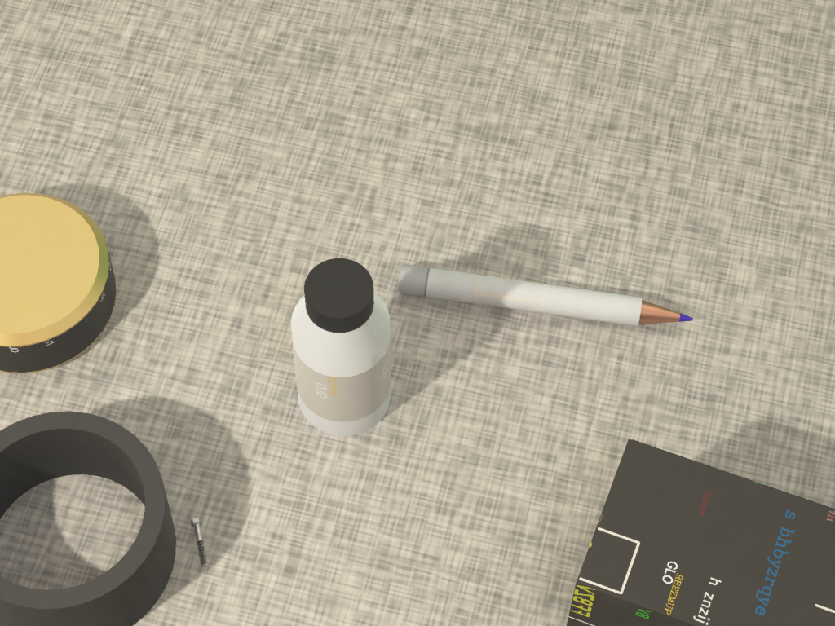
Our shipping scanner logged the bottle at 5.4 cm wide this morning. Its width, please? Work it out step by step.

Physical size = 5.4 cm (from the question)
Answer: 5.4 cm
